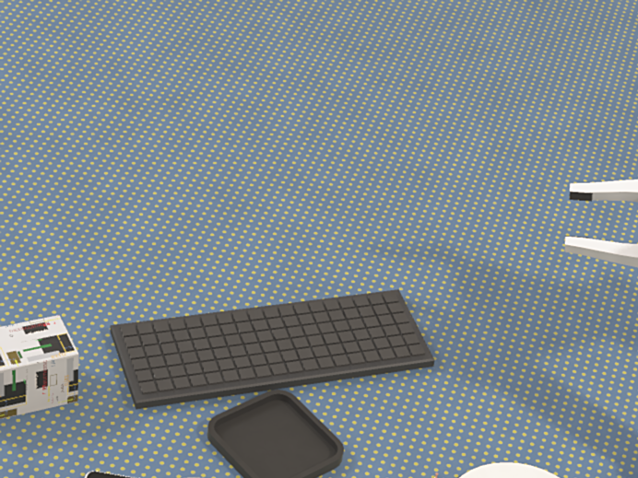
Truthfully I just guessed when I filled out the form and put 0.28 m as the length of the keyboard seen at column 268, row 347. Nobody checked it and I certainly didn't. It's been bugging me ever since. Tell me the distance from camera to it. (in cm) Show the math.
Real size ≈ 35.7 cm
Edges: (121, 367), (416, 325)
Size in the image = √((416 - 121)² + (367 - 325)²) = 298 px
Focal length ≈ 1710 px
Distance from the camera = focal length × real size / size in the image = 1710 × 35.7 / 298 = 204.9 cm
